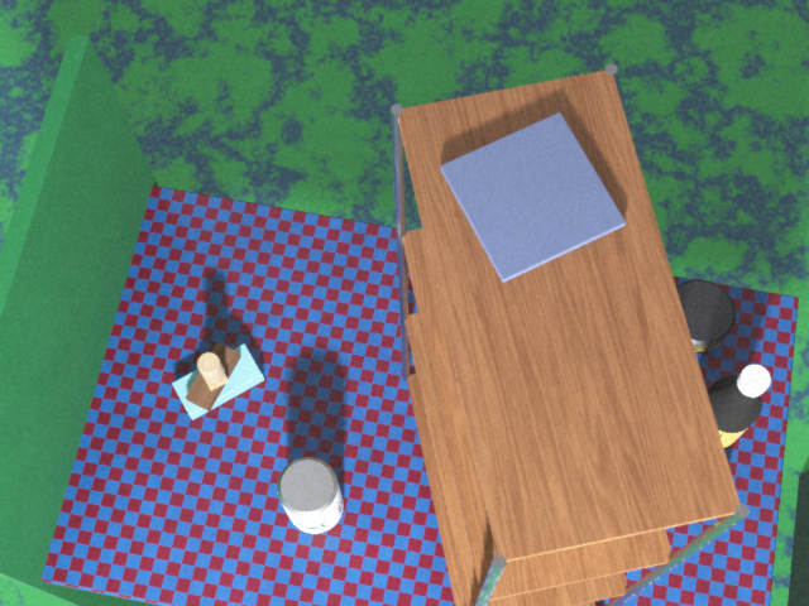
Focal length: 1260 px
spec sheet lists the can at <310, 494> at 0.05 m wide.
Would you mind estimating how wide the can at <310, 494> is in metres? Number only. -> 0.05
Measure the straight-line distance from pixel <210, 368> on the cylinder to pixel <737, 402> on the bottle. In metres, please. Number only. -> 0.47
